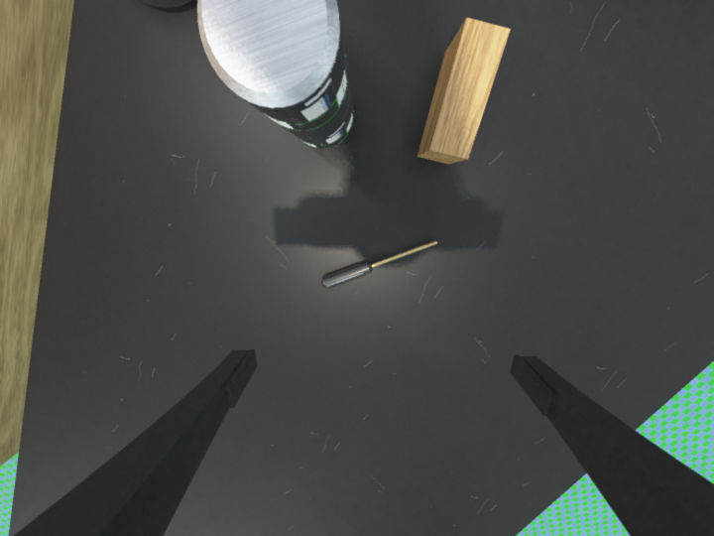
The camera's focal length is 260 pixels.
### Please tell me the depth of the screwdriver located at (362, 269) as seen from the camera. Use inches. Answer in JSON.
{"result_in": 9.8}

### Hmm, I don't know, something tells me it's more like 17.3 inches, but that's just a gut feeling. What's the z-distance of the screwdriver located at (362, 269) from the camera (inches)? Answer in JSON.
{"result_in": 9.8}

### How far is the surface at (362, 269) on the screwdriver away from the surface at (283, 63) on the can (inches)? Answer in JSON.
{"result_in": 6.8}

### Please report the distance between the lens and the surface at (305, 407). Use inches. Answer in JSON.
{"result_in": 12.5}

